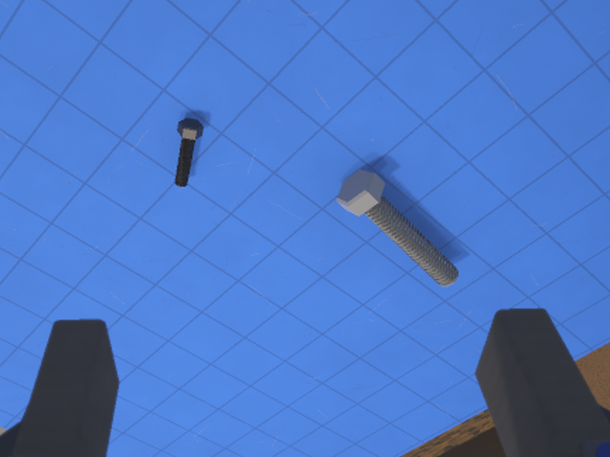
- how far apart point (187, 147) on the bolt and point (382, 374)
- 25.3 cm
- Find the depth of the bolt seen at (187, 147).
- 34 cm
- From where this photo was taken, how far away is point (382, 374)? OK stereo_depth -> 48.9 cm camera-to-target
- 48.9 cm
